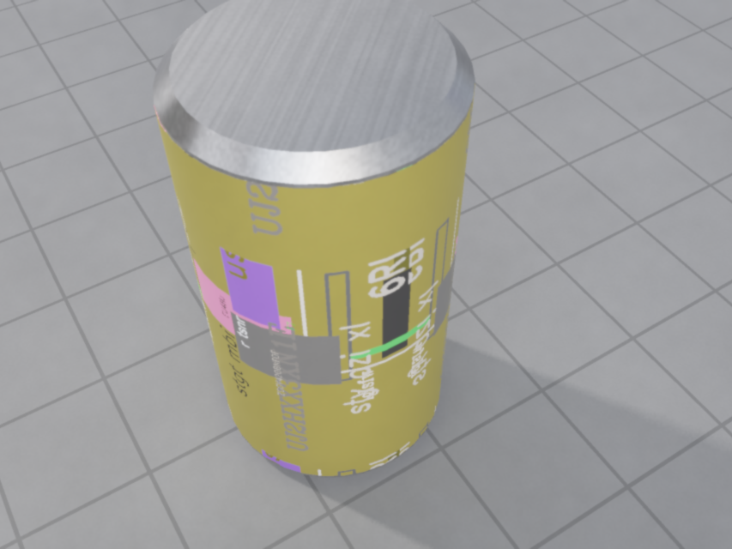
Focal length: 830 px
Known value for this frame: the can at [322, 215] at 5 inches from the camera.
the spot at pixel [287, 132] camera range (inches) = 5
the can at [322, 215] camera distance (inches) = 5
